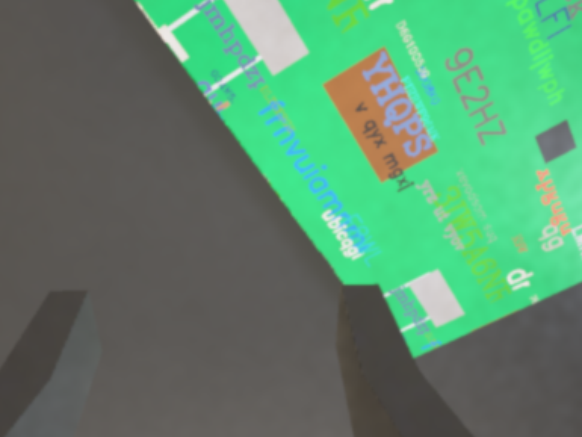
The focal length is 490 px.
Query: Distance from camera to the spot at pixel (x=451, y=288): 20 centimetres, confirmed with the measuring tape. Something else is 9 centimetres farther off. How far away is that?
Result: 29 centimetres
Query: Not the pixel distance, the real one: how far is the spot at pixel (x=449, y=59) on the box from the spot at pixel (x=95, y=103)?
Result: 11.5 centimetres
